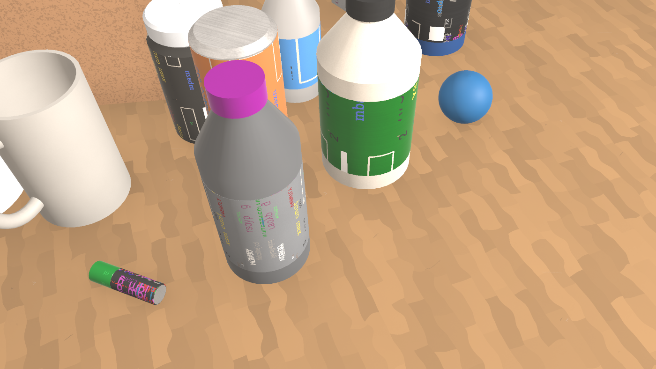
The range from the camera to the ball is 42.5 cm.
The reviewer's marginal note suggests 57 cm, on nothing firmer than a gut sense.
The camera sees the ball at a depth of 42.5 cm.
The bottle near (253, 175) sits 28.4 cm from the camera.
